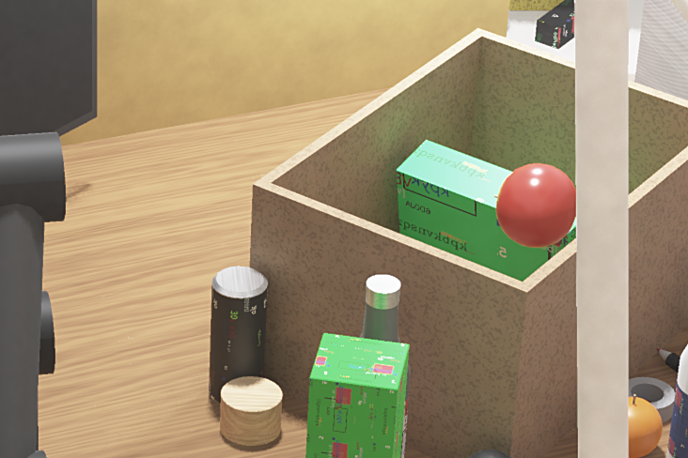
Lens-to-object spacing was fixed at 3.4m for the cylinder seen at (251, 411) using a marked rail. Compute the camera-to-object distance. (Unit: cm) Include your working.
Distance ≈ 340.0 cm (from the question)
Answer: 340.0 cm
